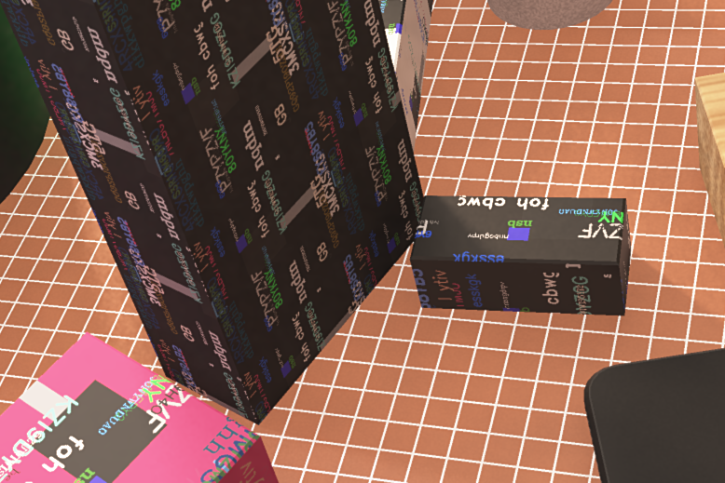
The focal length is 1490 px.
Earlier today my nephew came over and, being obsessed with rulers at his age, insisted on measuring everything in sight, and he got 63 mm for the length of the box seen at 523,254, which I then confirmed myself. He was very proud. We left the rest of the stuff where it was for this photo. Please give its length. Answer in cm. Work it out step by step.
Actual size: about 6.3 cm (from the question)
There's nothing to calculate: the length is 6.3 cm.
